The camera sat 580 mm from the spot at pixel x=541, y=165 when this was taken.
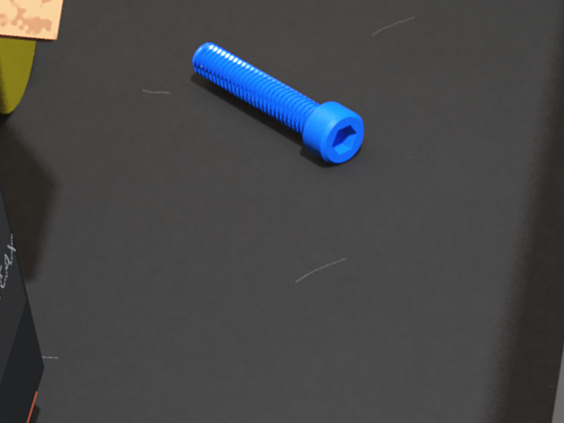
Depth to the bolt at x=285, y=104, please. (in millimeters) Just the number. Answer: 591
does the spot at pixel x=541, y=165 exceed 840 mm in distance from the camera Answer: Nope.
